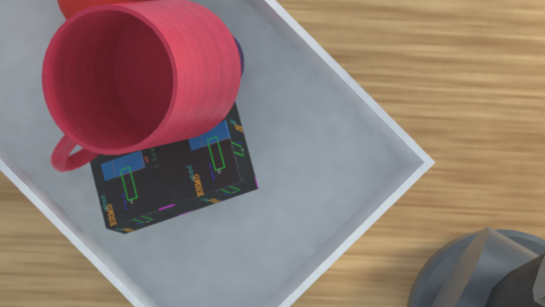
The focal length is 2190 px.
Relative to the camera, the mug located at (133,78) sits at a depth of 1.4 m.
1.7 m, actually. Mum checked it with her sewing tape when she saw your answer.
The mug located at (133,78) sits 1.7 m from the camera.
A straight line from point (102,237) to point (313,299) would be 0.2 m long.
